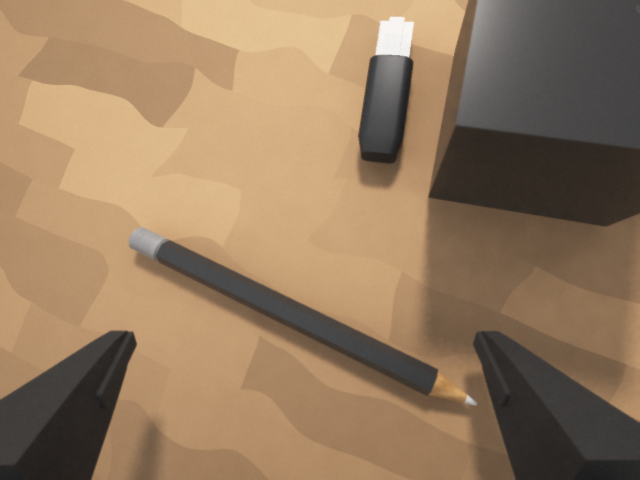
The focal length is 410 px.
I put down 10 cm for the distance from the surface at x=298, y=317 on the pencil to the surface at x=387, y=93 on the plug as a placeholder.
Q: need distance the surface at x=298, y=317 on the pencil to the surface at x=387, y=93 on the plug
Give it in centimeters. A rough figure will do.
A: 8 cm
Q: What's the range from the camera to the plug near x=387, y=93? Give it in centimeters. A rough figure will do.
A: 14 cm
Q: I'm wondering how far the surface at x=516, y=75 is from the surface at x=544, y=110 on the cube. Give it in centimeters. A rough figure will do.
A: 1 cm
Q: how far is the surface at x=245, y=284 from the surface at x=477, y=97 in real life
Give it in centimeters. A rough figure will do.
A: 9 cm
